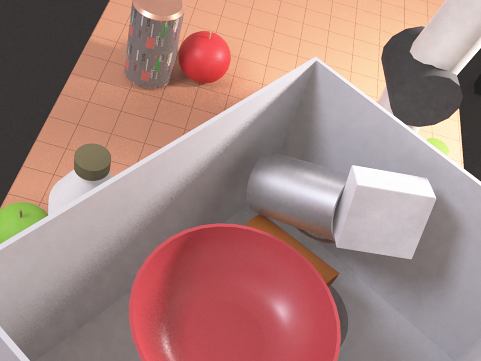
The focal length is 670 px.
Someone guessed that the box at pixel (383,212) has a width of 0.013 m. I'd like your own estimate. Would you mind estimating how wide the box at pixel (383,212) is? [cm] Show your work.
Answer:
Distance from the camera ≈ 60.8 cm
Opposite edges: (338, 205), (427, 220)
Size in pixels = √((427 - 338)² + (220 - 205)²) = 90 px
Actual size = distance from the camera · size in pixels / focal length = 60.8 · 90 / 670 = 8.2 cm
